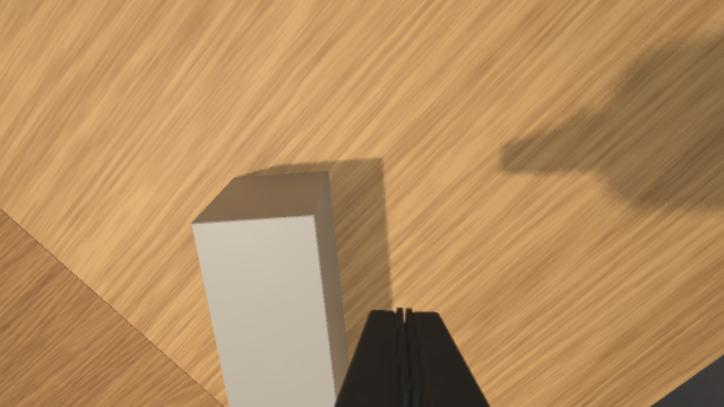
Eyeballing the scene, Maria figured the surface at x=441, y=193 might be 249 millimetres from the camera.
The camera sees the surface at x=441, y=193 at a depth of 260 millimetres.
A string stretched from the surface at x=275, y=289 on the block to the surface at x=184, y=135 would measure 99 millimetres.
